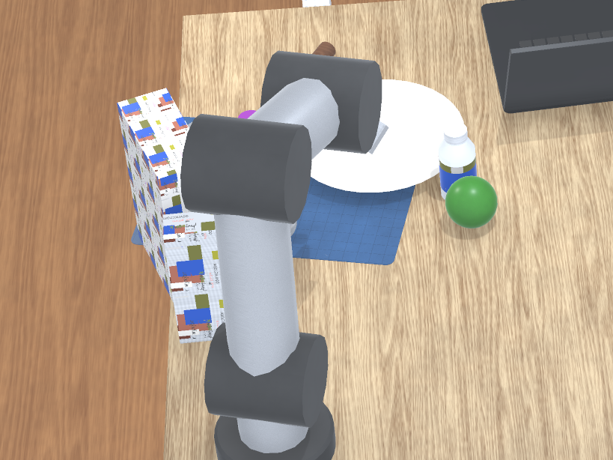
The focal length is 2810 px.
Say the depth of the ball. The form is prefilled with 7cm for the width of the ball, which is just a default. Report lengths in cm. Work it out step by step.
Actual size: about 6.5 cm
Edge pixels: (445, 202), (497, 202)
Size in the image = 497 - 445 = 52 px
Distance from the camera = focal length * actual size / size in the image = 2810 * 6.5 / 52 = 351.2 cm
